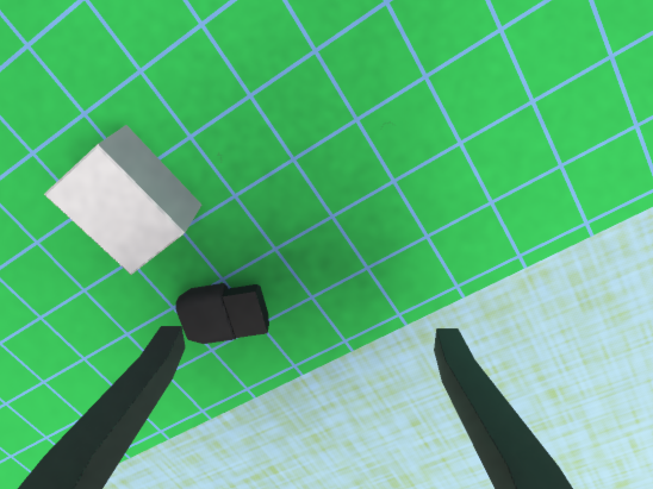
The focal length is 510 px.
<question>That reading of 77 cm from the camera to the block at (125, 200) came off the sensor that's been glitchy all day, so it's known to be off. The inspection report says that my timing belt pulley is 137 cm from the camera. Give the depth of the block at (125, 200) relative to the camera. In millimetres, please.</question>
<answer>178</answer>
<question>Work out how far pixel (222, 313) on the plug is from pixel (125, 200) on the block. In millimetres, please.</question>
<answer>64</answer>
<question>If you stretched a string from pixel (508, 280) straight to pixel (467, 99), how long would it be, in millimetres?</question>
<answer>81</answer>
